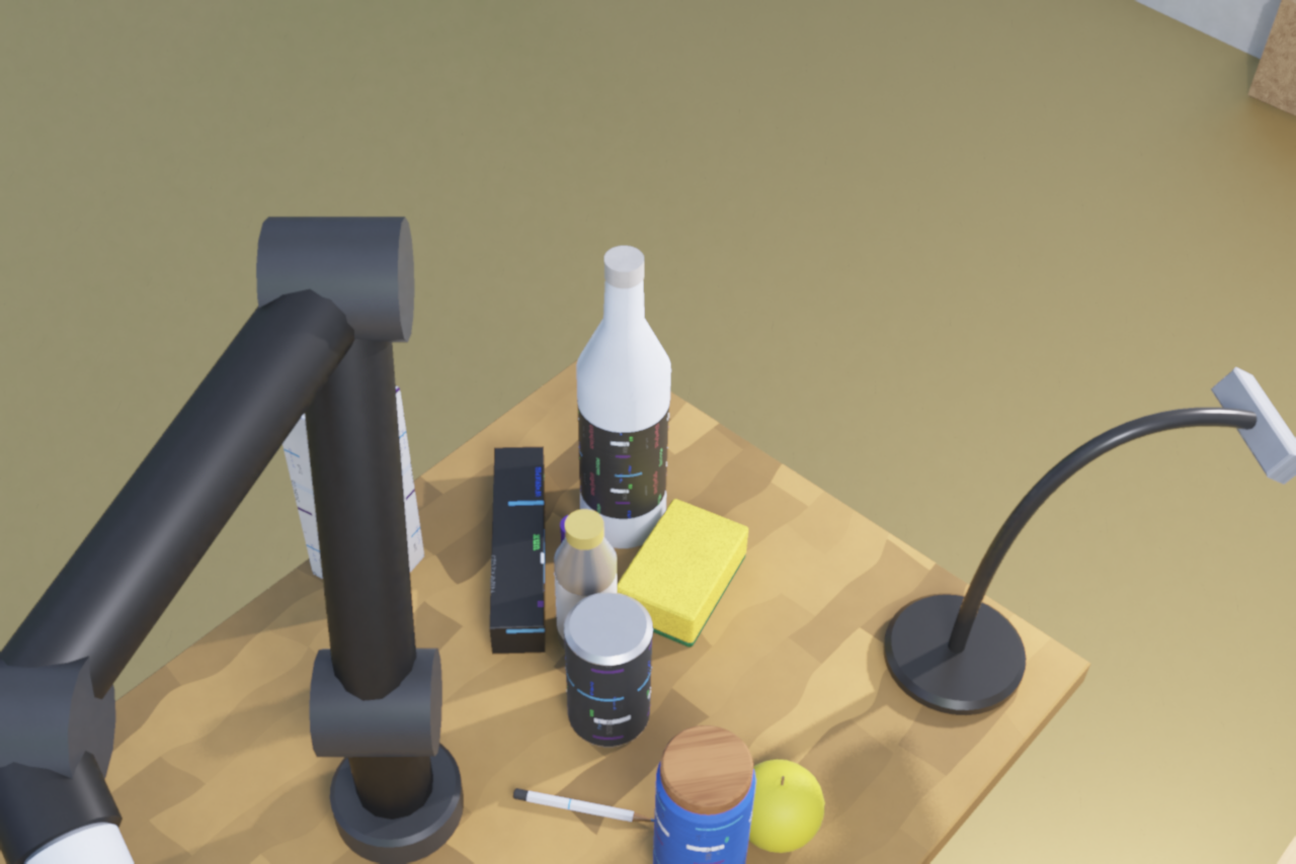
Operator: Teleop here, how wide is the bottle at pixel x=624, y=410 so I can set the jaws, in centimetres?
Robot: 7.3
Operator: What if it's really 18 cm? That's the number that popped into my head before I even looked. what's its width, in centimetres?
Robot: 7.3
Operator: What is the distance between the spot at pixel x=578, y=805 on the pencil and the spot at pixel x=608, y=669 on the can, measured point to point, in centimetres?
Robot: 11.9
